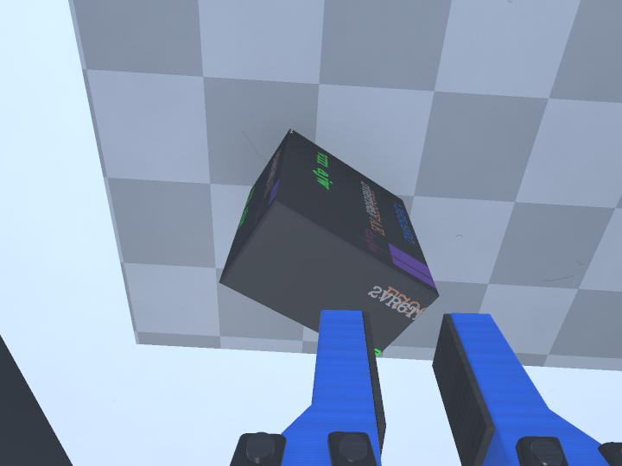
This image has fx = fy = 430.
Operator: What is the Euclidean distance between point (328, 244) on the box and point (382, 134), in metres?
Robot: 0.082 meters
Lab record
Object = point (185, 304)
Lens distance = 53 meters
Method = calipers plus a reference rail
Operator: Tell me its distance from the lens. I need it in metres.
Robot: About 0.246 meters, going by the photo. Is 53 meters a typo?
